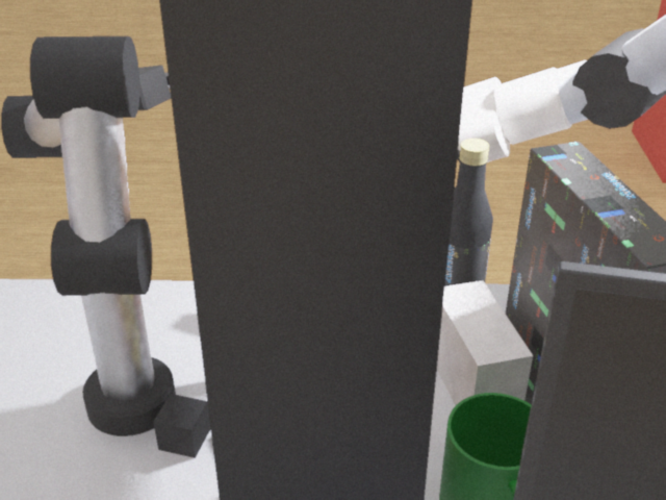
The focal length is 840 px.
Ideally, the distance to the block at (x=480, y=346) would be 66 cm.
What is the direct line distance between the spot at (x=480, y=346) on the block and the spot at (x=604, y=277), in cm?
47.9

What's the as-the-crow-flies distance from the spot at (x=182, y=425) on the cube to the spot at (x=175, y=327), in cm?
20.6

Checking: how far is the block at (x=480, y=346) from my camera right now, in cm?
84.5

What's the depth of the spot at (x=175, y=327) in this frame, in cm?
101.3

